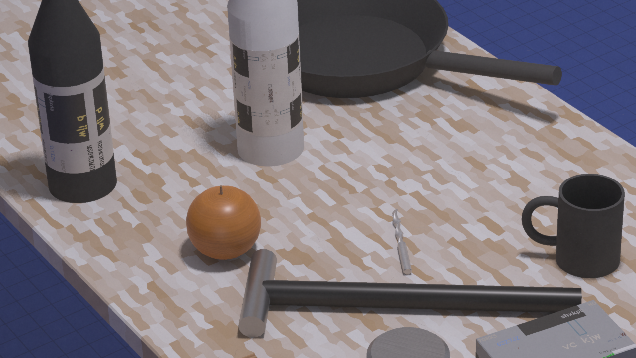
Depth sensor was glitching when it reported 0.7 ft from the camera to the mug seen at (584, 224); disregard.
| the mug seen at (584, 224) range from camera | 6.2 ft. |
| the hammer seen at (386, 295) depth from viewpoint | 6.1 ft. |
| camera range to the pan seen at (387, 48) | 7.5 ft. |
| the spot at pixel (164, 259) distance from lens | 6.5 ft. |
